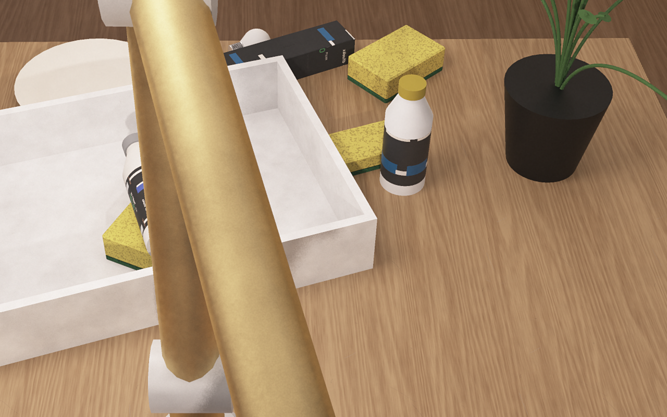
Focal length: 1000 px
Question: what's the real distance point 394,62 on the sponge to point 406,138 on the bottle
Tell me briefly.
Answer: From point 394,62 on the sponge to point 406,138 on the bottle it is 215 mm.

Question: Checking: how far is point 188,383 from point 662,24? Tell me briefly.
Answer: Measured in 3D, the distance from point 188,383 to point 662,24 is 2113 mm.

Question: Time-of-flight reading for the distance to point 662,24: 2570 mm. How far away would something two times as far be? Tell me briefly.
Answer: It works out to 5140 mm.

